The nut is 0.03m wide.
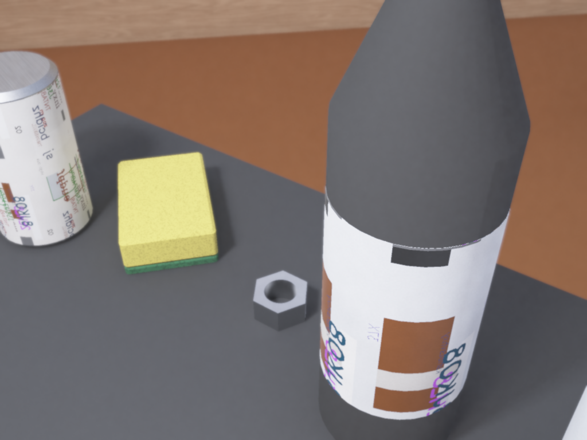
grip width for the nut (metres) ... 0.03
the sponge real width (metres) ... 0.06
